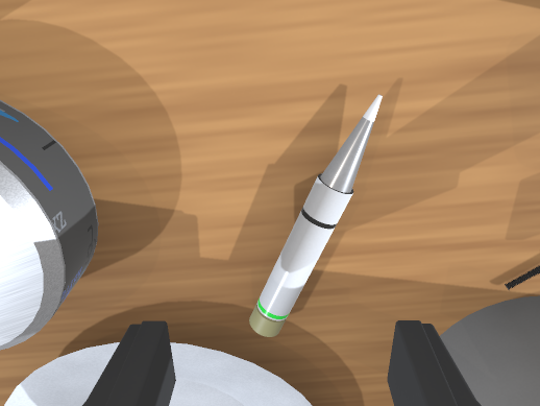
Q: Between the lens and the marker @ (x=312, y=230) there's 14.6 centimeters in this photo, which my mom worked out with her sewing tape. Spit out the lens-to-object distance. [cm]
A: 14.6
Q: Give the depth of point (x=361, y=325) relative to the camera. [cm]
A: 18.2
